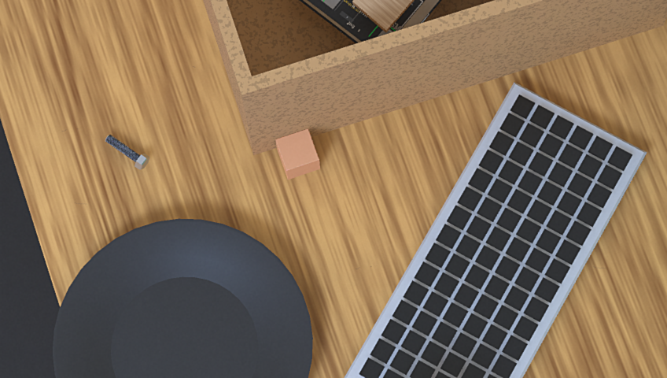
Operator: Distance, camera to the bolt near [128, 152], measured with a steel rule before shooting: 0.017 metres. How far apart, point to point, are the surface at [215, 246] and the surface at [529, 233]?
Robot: ~0.27 metres
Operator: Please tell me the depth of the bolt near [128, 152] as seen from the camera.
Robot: That 0.017 metres doesn't fit this picture. I'd estimate 1.77 metres.
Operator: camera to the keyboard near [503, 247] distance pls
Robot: About 1.74 metres.
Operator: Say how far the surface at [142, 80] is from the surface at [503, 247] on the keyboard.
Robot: It comes to 0.35 metres.
